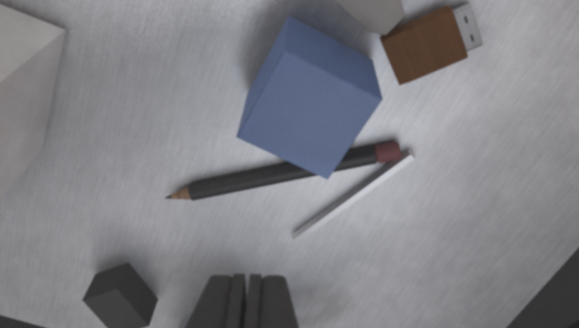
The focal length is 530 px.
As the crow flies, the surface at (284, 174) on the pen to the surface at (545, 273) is 0.154 metres.
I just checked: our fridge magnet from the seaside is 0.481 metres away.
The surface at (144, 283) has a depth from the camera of 0.3 metres.
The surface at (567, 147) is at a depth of 0.245 metres.
